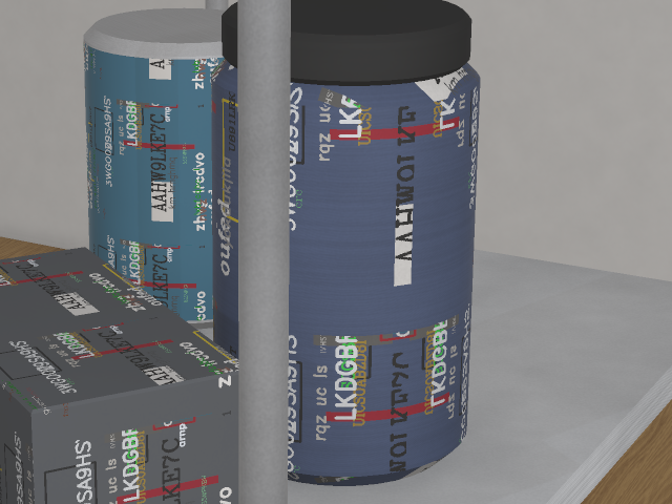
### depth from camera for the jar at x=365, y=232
55.5 centimetres

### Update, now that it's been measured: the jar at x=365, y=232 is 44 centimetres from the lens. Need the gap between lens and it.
44 centimetres

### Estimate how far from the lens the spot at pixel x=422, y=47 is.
43.4 centimetres

